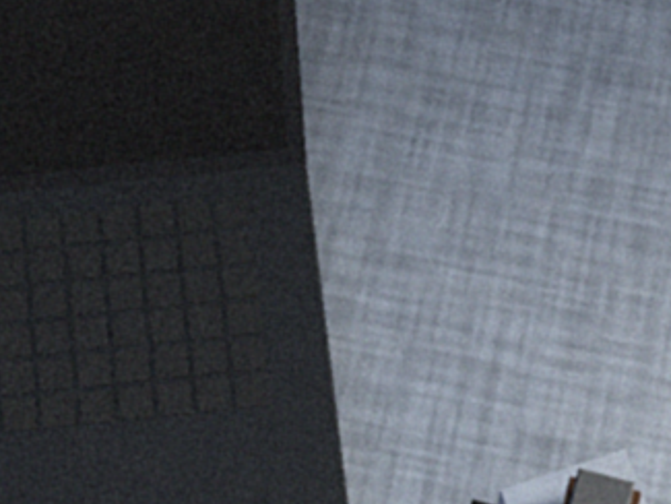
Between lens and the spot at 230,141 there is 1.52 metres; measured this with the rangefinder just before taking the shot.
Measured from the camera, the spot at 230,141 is 1.52 metres away.
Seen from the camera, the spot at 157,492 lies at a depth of 1.47 metres.
